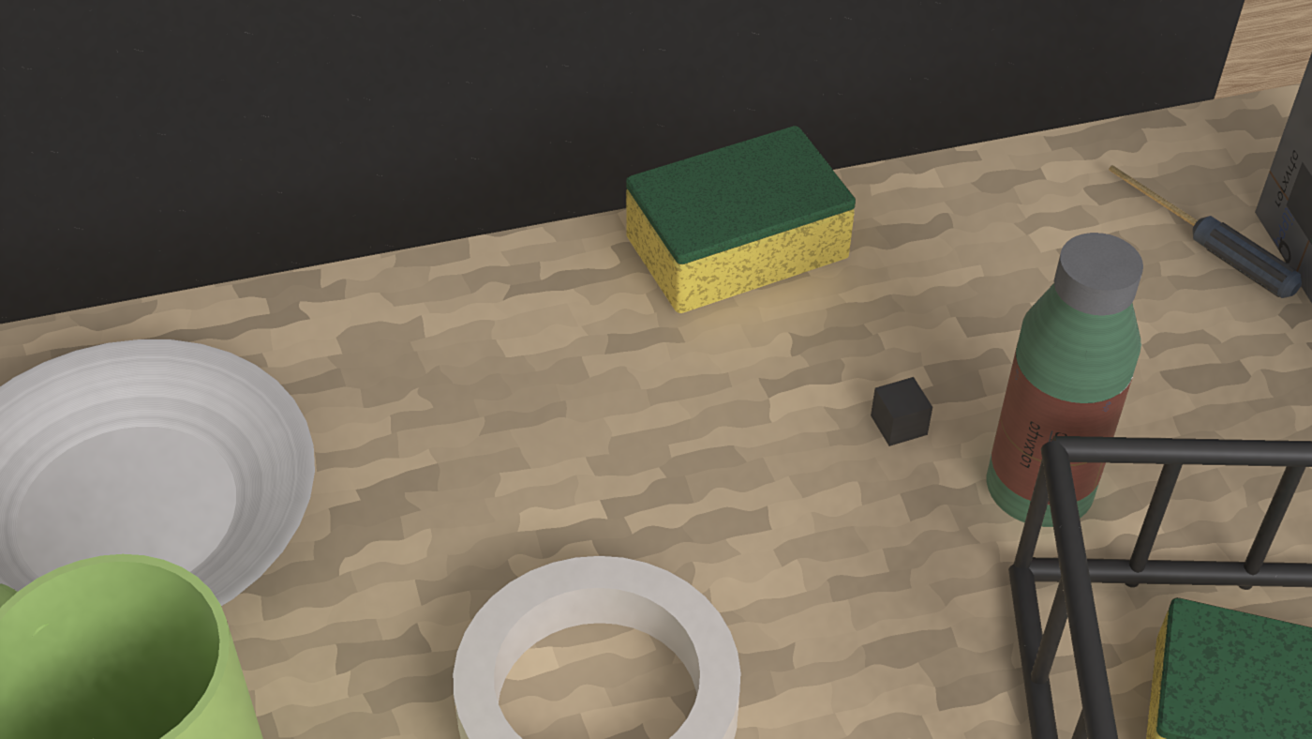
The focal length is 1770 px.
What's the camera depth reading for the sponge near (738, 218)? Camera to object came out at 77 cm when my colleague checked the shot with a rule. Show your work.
Depth = 77.0 cm, as given
No estimate is needed, so the answer is 77.0 cm.
